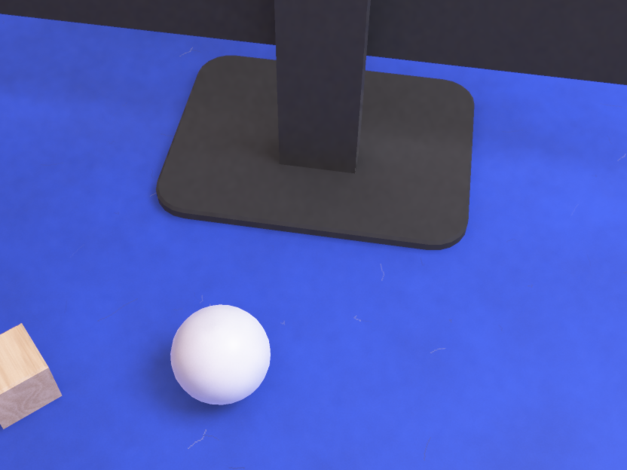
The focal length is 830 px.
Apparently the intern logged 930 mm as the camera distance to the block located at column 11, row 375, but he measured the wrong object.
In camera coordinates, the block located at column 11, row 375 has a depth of 458 mm.
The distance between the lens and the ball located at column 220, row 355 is 448 mm.
